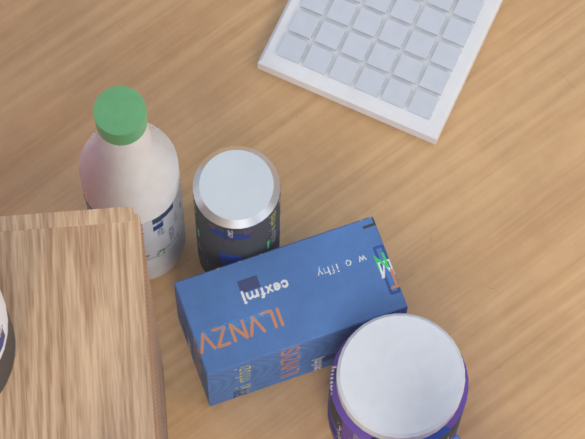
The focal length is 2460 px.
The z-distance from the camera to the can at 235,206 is 1.5 metres.
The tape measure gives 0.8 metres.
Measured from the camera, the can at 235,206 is 0.8 metres away.
